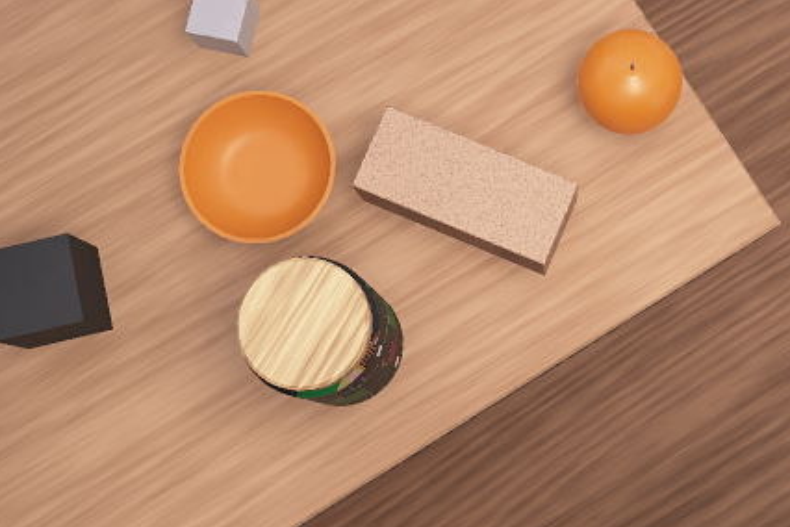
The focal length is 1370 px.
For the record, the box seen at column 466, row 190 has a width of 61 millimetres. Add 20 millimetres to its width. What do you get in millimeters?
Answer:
81 millimetres
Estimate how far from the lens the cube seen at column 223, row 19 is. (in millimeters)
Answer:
approx. 884 millimetres
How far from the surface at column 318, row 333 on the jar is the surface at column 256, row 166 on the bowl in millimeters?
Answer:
approx. 197 millimetres
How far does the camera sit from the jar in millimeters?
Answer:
approx. 747 millimetres
